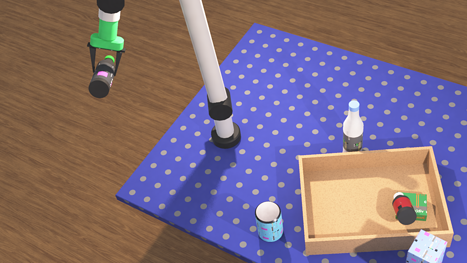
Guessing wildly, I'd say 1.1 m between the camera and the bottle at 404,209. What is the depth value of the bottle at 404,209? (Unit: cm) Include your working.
Actual size ≈ 5.0 cm
Endpoints: (395, 212), (412, 204)
Size in pixels = sqrt((412 - 395)^2 + (212 - 204)^2) = 19 px
Focal length ≈ 640 px
Depth = focal length * actual size / size in pixels = 640 * 5.0 / 19 = 168.4 cm
